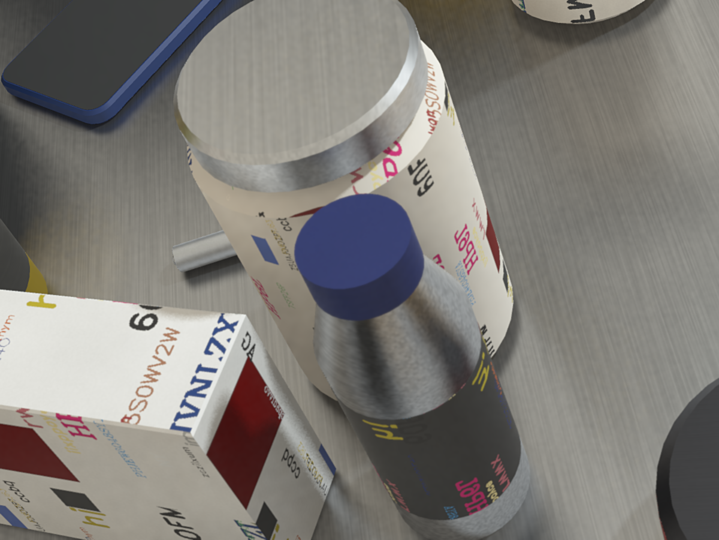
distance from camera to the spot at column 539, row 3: 52 centimeters.
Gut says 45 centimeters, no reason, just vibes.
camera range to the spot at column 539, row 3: 52 centimeters.
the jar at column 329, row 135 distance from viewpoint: 34.6 centimeters.
